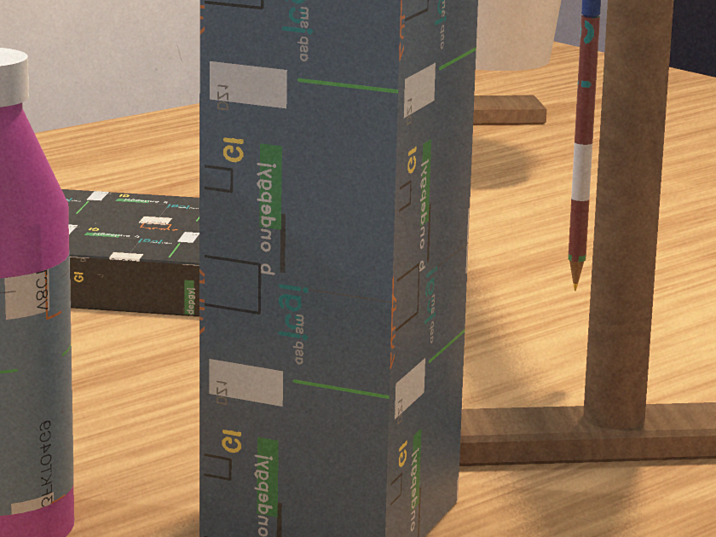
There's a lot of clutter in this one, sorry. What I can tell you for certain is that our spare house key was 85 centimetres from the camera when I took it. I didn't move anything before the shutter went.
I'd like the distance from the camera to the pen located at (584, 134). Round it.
83 centimetres

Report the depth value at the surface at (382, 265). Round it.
66 centimetres

